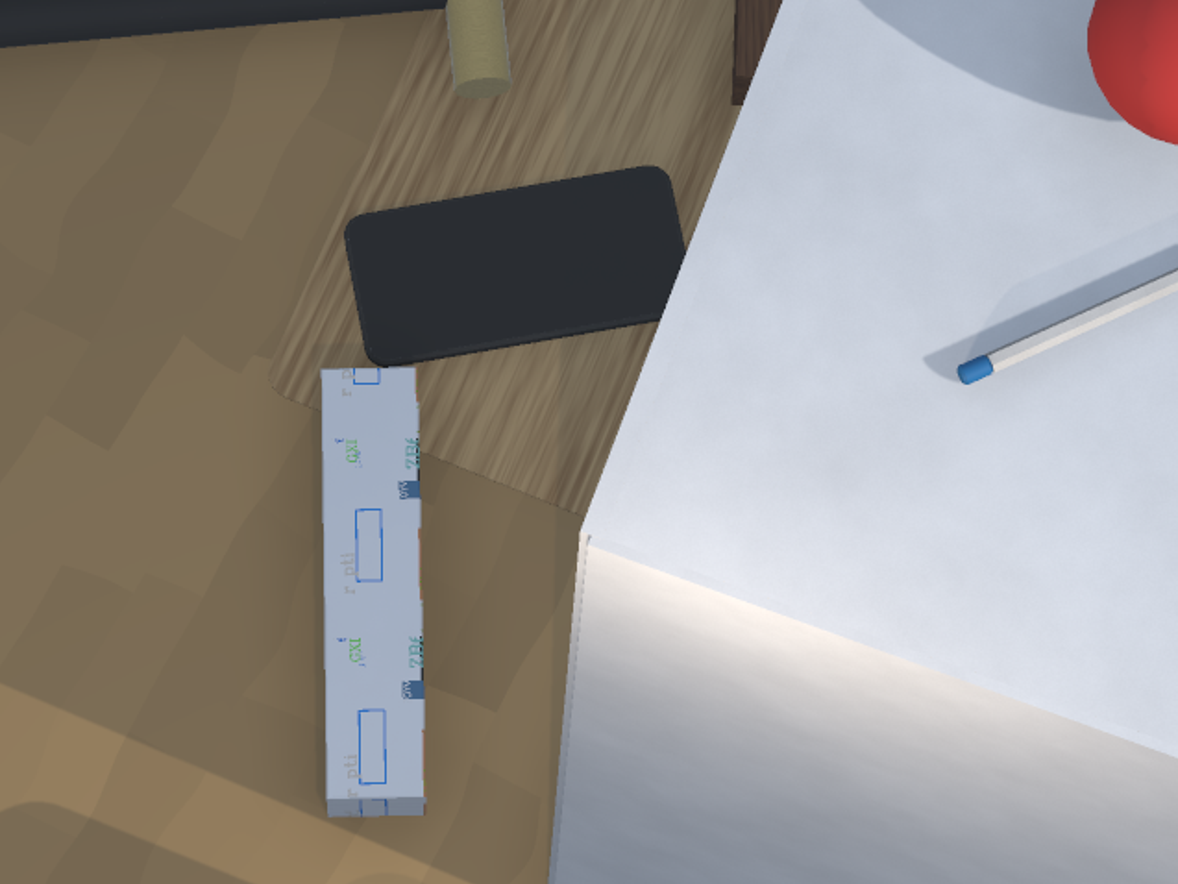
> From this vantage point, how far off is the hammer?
Approximately 2.53 meters.
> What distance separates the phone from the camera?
Approximately 2.5 meters.
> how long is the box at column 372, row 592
Approximately 0.2 meters.
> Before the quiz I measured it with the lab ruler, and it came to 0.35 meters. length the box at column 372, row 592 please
0.35 meters.
